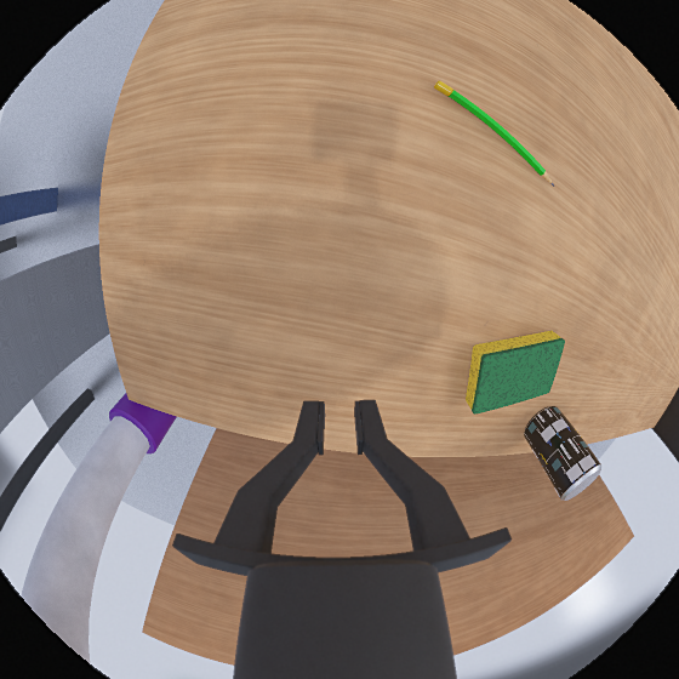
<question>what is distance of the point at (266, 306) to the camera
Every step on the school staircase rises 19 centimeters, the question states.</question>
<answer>19.9 centimeters.</answer>
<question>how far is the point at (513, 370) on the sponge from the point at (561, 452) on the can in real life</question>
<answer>14.5 centimeters.</answer>
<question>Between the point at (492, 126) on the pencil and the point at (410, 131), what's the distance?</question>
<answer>7 centimeters.</answer>
